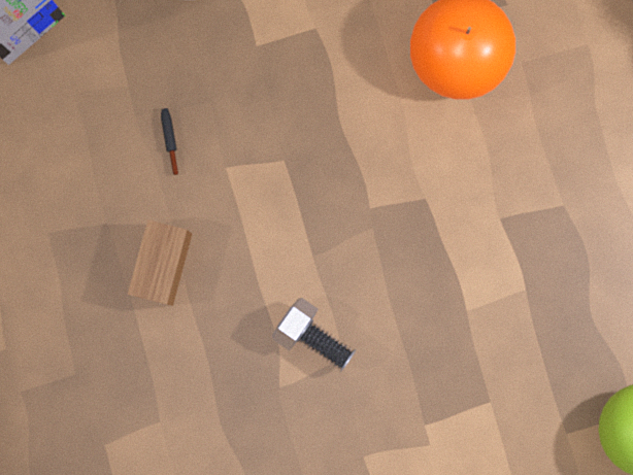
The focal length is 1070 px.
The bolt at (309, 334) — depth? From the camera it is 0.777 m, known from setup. 0.777 m.
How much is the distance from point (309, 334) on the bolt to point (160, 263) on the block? Straight line: 0.12 m.
